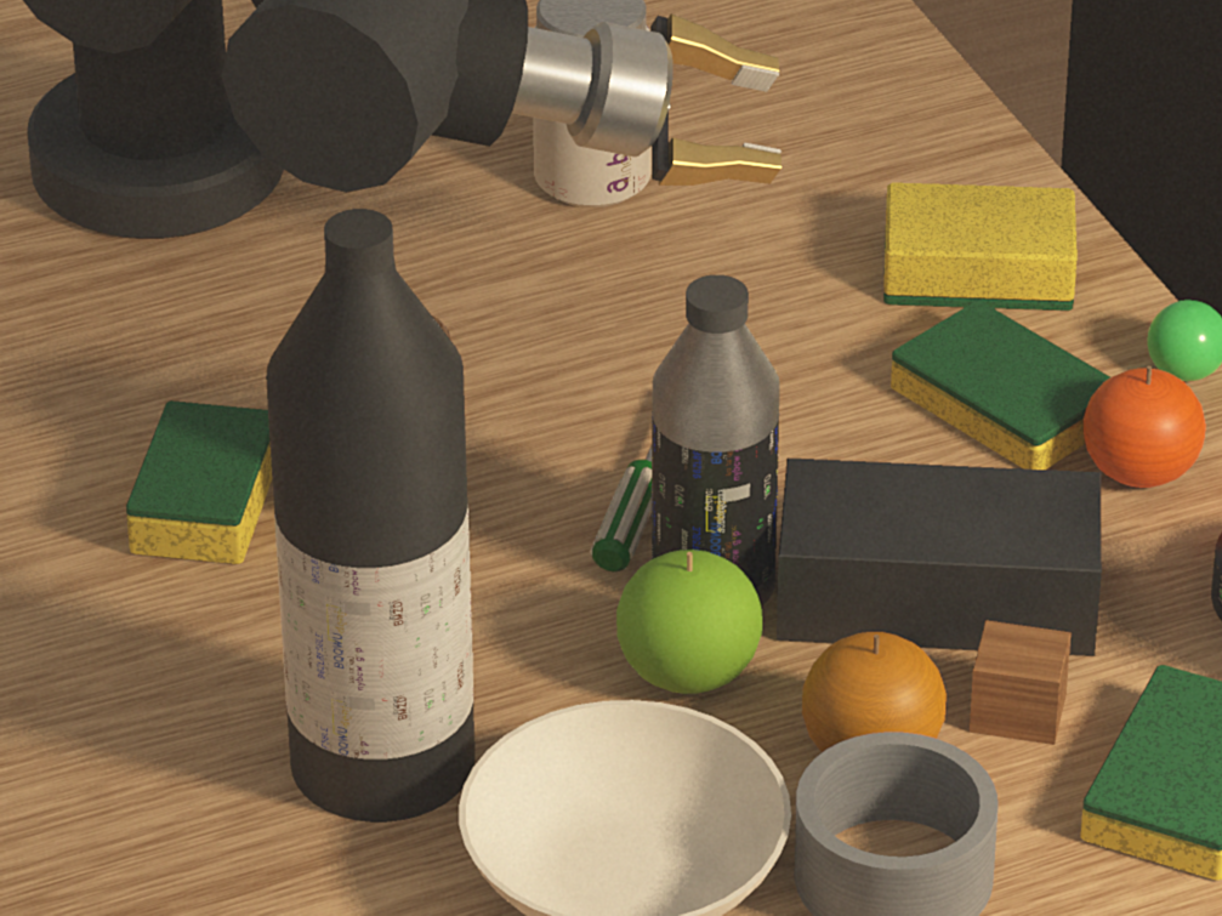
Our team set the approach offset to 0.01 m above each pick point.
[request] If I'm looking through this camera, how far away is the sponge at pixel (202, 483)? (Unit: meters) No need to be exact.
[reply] 2.3
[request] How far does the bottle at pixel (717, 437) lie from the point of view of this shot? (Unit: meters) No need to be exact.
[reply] 2.2
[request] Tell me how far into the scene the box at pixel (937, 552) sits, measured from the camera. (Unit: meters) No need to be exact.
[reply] 2.2
